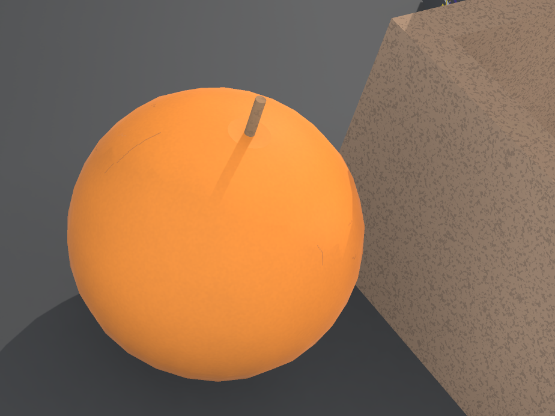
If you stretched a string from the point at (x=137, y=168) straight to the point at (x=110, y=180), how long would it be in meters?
0.007 m

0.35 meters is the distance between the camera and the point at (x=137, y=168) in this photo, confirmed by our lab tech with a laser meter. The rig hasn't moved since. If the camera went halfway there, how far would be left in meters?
0.175 m

